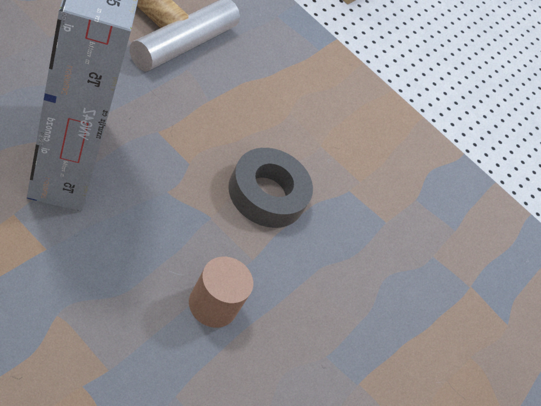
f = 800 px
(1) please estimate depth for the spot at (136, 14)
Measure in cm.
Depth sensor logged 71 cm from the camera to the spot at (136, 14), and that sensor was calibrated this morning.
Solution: 71 cm
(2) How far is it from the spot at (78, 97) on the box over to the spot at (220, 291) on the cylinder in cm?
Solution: 15.5 cm
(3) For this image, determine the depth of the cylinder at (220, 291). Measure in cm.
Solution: 53.2 cm
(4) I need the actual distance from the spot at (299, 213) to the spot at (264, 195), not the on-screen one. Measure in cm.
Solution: 3.3 cm
